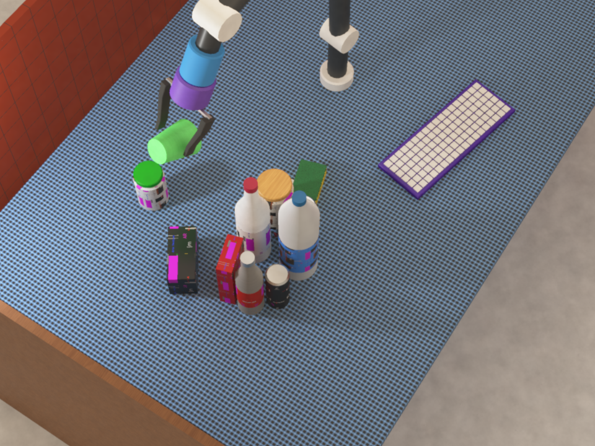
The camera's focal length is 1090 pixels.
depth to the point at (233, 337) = 2.43 m
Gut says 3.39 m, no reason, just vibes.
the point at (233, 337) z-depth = 2.43 m
